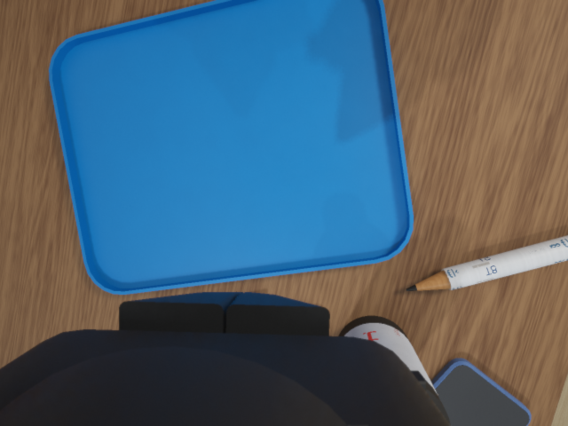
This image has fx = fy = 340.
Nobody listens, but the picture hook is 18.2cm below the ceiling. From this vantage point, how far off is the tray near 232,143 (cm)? Approx. 26.9cm.
